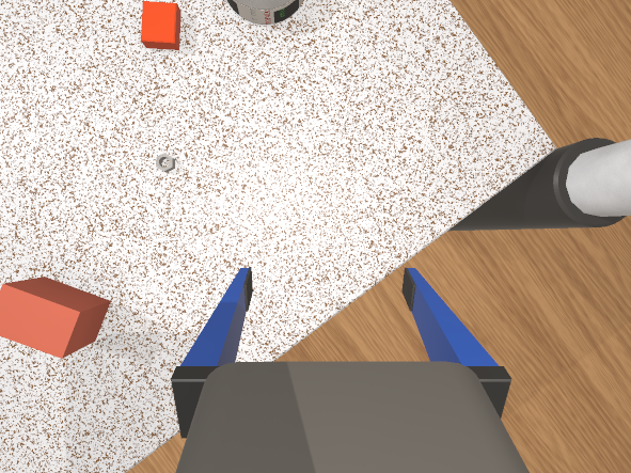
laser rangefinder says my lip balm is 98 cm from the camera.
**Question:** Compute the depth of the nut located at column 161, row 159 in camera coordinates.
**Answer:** 39 cm

